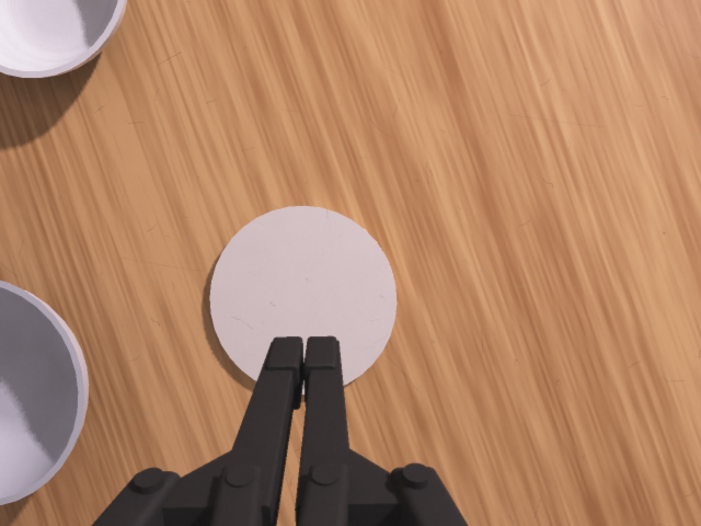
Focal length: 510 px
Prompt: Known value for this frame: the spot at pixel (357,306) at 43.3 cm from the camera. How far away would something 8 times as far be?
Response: 346.4 cm

